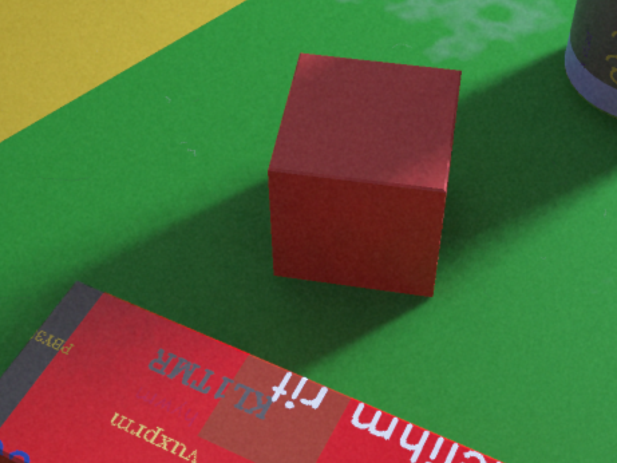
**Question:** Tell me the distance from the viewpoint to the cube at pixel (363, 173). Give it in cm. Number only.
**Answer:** 28.9

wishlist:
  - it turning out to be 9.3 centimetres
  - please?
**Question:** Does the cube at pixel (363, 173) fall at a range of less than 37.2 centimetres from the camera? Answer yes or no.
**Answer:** Yes

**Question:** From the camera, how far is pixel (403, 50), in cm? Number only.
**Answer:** 38.7

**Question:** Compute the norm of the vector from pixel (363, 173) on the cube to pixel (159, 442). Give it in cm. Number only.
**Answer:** 8.7

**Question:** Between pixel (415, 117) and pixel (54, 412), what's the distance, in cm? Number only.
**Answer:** 12.2

